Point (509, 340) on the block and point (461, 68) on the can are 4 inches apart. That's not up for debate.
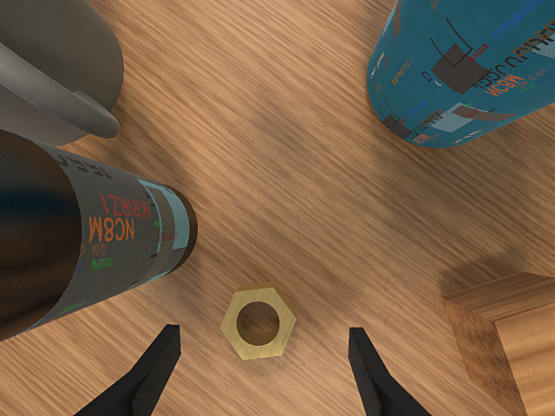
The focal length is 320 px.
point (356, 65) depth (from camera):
6.9 inches
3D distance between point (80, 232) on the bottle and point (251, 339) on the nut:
4.2 inches
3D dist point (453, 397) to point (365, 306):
2.5 inches
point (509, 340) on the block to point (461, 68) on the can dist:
4 inches
